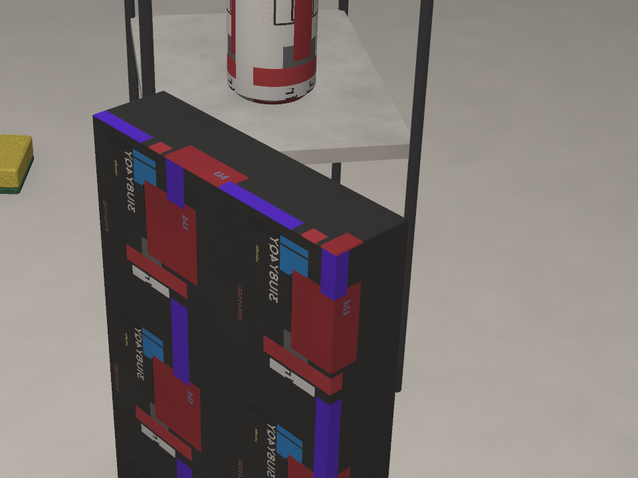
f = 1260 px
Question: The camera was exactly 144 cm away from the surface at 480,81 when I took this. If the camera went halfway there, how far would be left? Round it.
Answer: 72 cm

